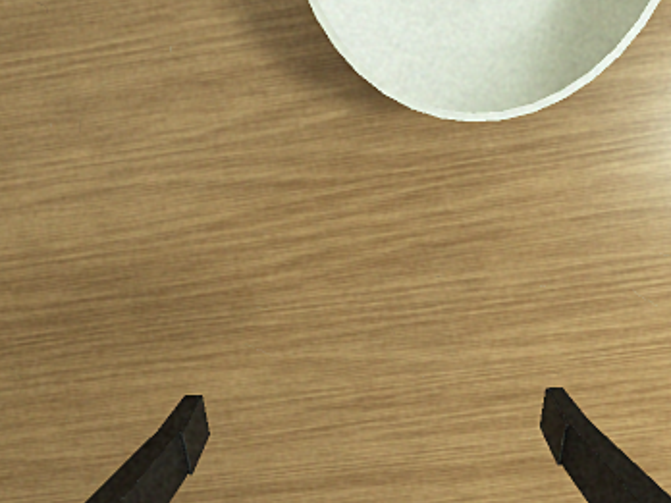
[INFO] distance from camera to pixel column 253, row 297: 25.1 cm.
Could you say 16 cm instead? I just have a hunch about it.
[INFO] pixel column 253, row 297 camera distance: 25.1 cm.
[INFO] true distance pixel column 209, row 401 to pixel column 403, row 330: 11.4 cm.
